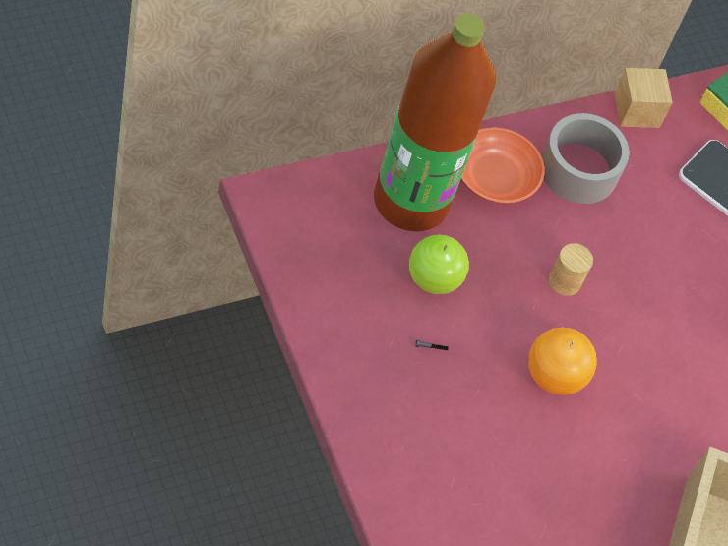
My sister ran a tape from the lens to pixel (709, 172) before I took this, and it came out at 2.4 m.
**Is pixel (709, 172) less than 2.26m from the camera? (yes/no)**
No.

